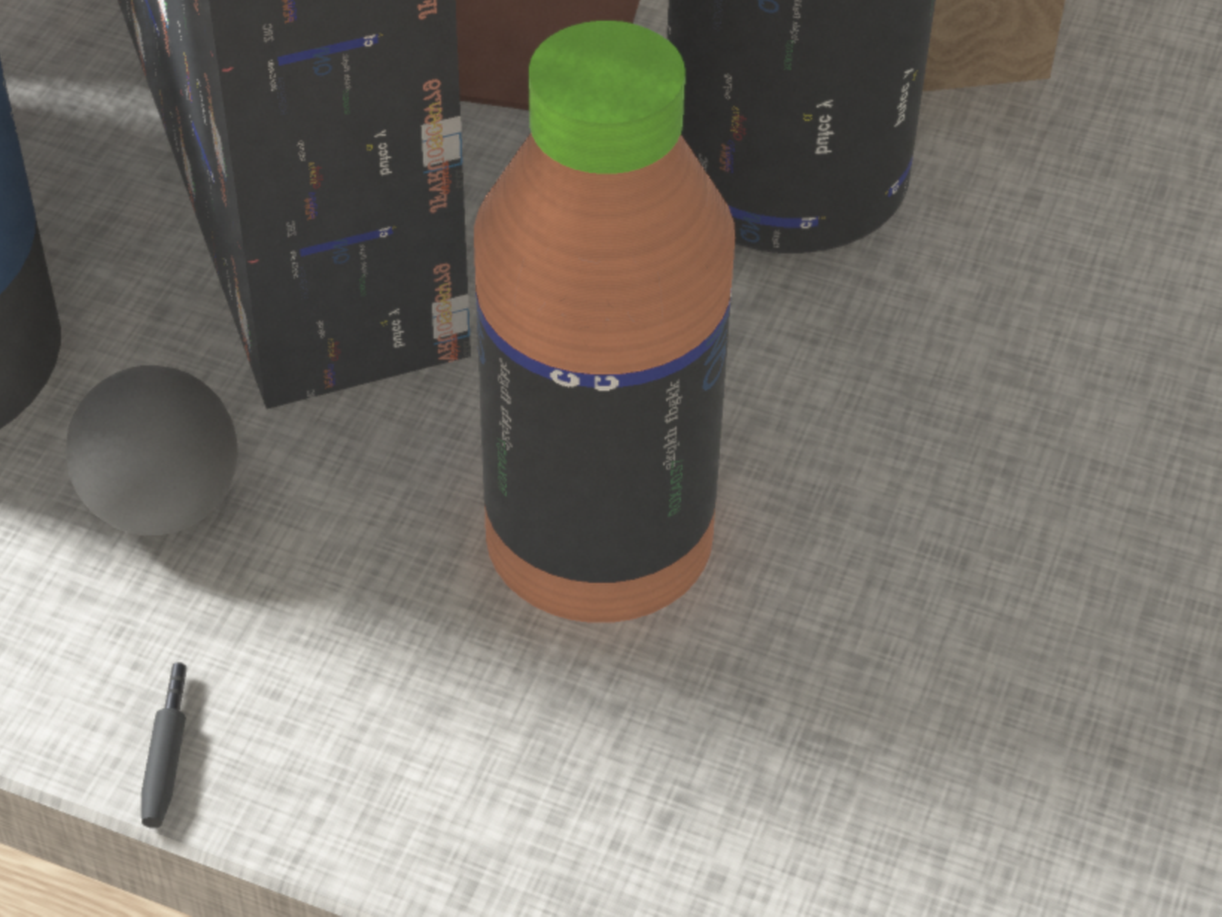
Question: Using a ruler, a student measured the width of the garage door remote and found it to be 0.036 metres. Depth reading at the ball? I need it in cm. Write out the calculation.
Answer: Actual size ≈ 3.9 cm
Endpoints: (66, 450), (237, 450)
Apparent size = 237 - 66 = 171 px
Focal length ≈ 2430 px
Depth = focal length · actual size / apparent size = 2430 · 3.9 / 171 = 55.4 cm
